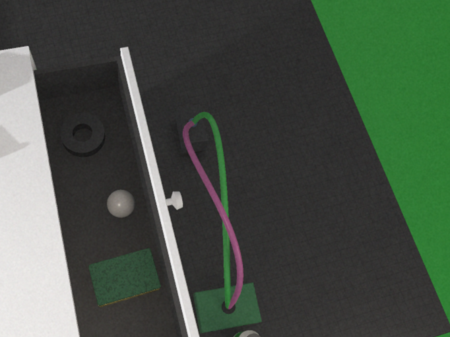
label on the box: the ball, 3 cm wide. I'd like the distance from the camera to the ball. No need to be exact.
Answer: about 54 cm
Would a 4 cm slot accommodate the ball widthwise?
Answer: yes
